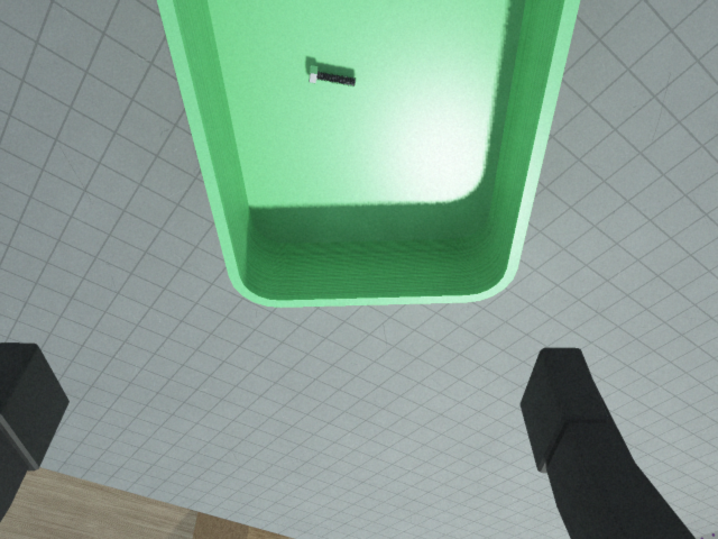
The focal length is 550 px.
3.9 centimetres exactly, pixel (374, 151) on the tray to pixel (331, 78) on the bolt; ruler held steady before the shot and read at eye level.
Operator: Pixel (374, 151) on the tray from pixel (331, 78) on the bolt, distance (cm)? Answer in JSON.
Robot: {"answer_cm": 3.9}
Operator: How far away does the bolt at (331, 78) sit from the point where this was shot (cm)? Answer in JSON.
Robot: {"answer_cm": 21.1}
